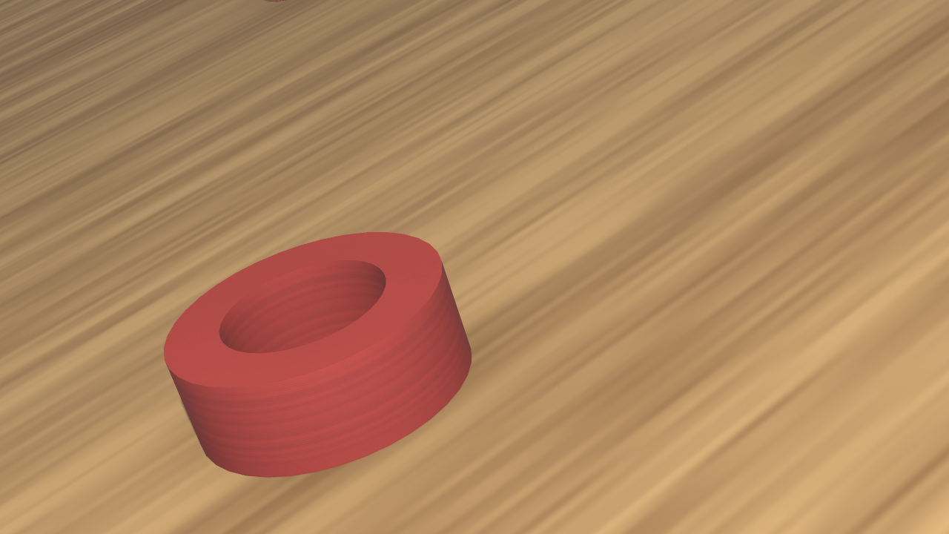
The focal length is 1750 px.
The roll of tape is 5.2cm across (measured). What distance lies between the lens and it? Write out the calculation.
Physical span ≈ 5.2 cm, as given
Opposite edges: (183, 404), (456, 306)
Span in pixels = √((456 - 183)² + (404 - 306)²) = 290 px
Distance = focal length × physical span / span in pixels = 1750 × 5.2 / 290 = 31.4 cm
